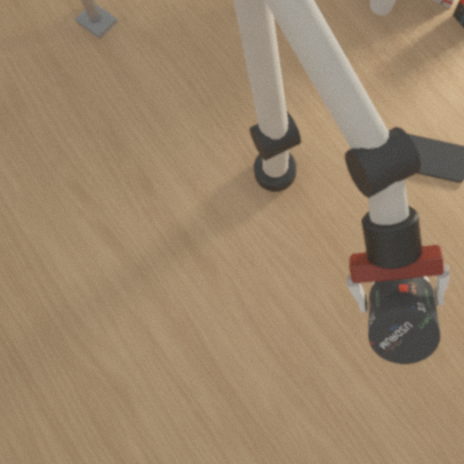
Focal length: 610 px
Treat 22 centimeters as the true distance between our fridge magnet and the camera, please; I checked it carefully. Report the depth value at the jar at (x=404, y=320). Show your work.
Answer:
Actual span ≈ 8.5 cm
Endpoints: (368, 325), (437, 318)
Span in the image = √((437 - 368)² + (325 - 318)²) = 69 px
Distance from the camera = focal length · actual span / span in the image = 610 · 8.5 / 69 = 75.1 cm
